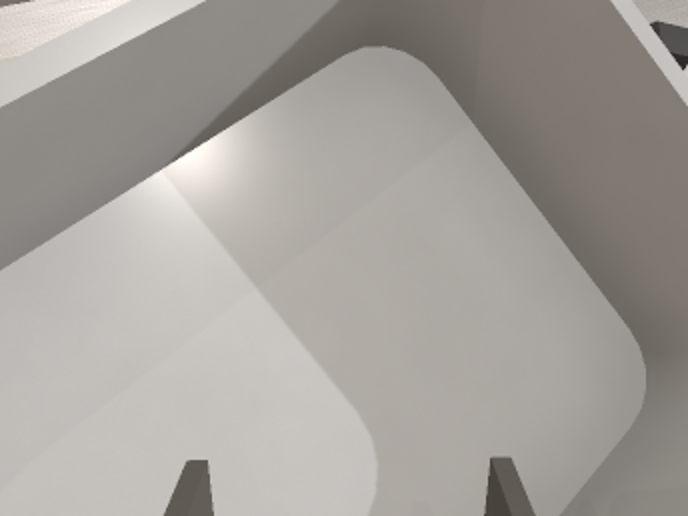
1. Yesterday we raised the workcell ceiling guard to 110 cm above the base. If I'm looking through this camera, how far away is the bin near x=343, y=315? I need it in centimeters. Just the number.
21.7
